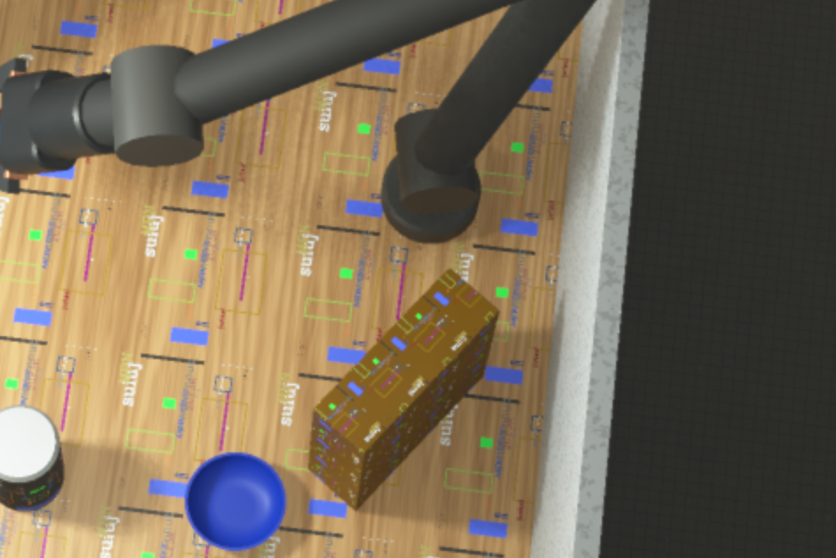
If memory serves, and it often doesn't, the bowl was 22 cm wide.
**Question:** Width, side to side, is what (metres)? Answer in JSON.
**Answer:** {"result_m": 0.09}

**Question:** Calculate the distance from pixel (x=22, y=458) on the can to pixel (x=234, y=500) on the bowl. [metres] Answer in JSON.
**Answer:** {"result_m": 0.22}

